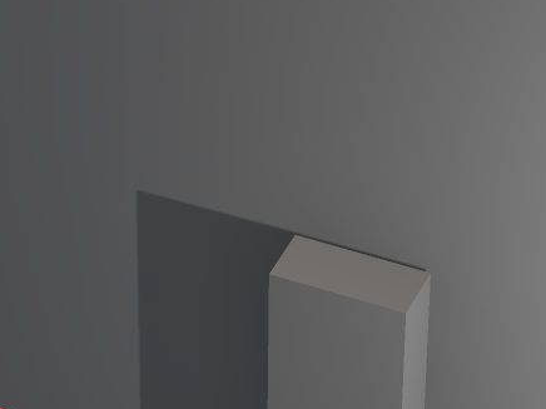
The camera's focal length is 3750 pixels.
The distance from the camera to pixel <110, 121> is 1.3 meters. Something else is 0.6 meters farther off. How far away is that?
1.9 meters
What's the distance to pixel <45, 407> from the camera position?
1.4 meters
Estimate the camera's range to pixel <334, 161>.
1.27 meters
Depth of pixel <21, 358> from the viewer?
1.39 meters
